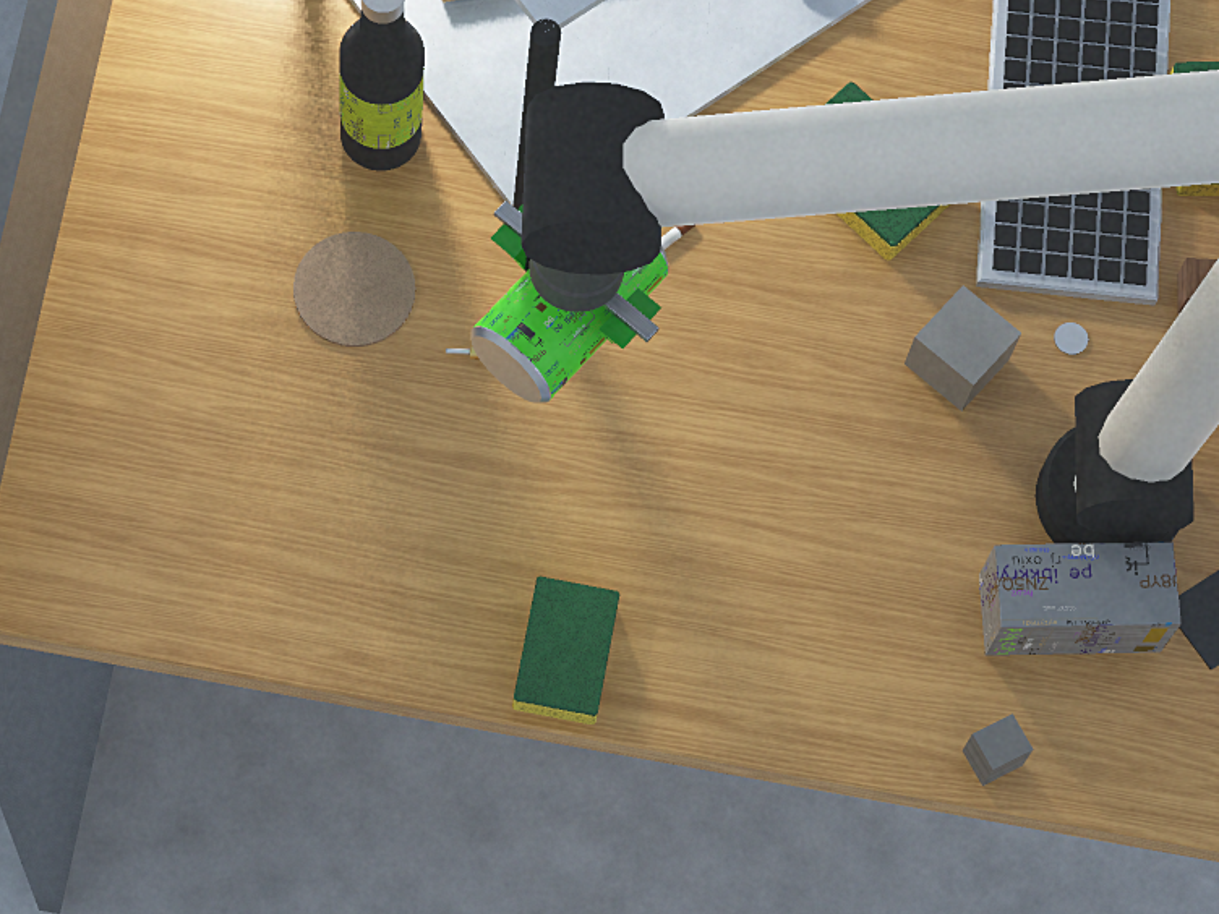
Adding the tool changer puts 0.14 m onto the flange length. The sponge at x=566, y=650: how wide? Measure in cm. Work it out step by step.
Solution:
Distance from the camera: about 255.7 cm
Opposite edges: (524, 642), (606, 658)
Span in the image = sqrt((606 - 524)^2 + (658 - 642)^2) = 84 px
Focal length: about 3690 px
Physical span = distance from the camera * span in the image / focal length = 255.7 * 84 / 3690 = 5.8 cm
